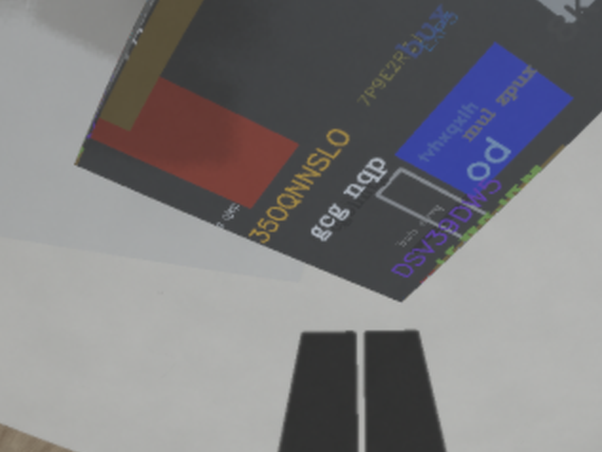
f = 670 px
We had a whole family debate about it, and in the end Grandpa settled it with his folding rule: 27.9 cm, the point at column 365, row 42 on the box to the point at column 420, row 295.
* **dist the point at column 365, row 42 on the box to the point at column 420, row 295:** 27.9 cm
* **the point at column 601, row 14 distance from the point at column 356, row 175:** 8.9 cm
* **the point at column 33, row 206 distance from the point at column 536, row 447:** 49.1 cm
